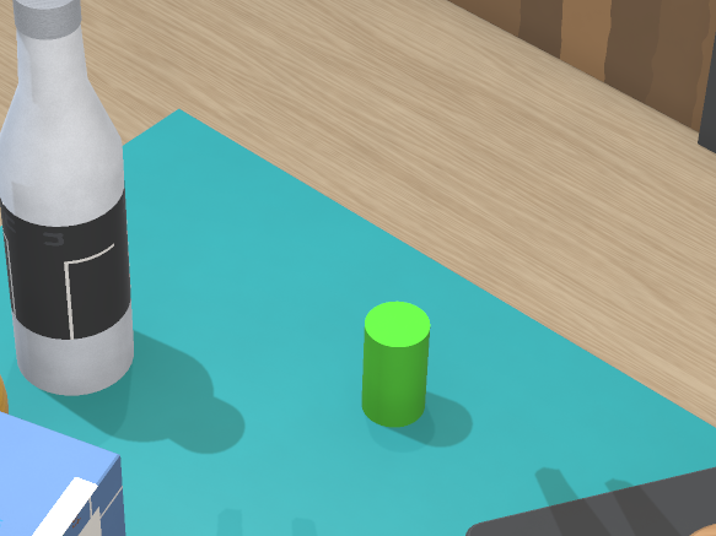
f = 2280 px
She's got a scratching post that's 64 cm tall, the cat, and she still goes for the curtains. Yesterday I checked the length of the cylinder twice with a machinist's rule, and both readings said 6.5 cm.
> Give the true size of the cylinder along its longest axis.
6.5 cm.
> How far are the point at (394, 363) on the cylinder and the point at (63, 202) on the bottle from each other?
18 cm
